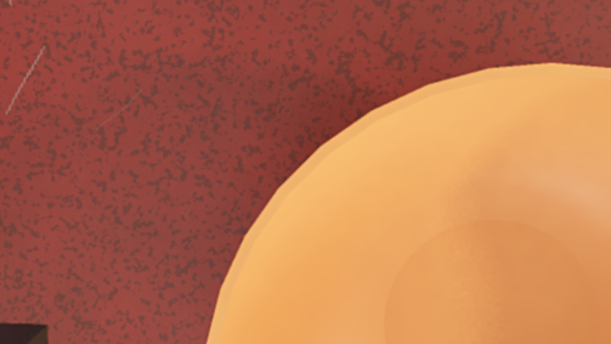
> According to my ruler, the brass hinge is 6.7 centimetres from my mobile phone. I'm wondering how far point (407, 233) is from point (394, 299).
2.5 centimetres or so.
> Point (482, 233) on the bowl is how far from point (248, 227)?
Roughly 8.5 centimetres in a straight line.
